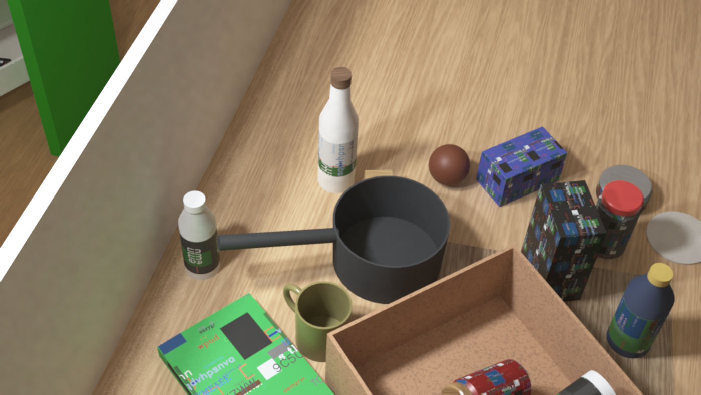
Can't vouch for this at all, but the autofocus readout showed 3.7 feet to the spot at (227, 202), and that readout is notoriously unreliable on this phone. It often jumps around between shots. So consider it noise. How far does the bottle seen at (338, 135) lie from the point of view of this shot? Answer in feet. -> Approx. 4.8 feet.
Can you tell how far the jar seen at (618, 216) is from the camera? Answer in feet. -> Approx. 4.7 feet.
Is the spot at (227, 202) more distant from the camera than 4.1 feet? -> Yes.
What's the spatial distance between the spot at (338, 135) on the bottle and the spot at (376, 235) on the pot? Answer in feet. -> Approx. 0.6 feet.
